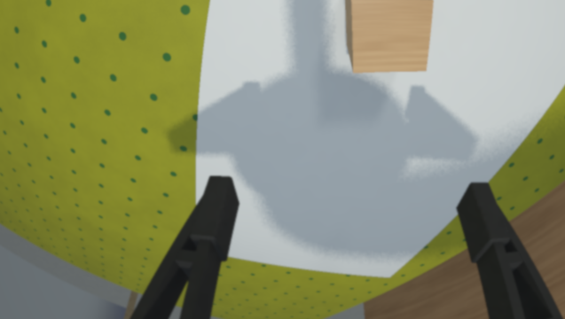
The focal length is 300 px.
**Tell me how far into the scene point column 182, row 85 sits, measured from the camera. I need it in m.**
Roughly 0.183 m

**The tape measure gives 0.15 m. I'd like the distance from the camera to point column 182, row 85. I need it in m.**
0.15 m

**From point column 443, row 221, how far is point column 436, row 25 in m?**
Roughly 0.162 m

